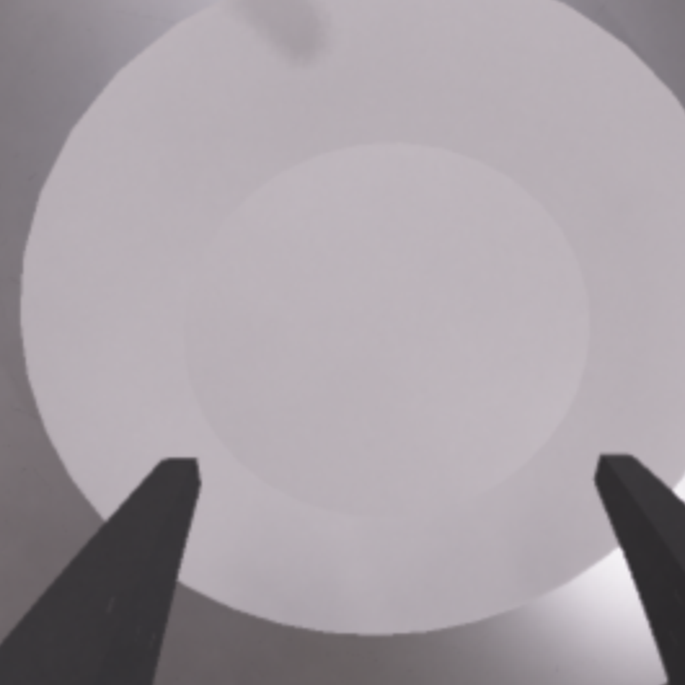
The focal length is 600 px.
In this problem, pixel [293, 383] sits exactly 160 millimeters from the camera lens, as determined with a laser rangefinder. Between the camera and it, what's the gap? The stated value is 160 millimeters.
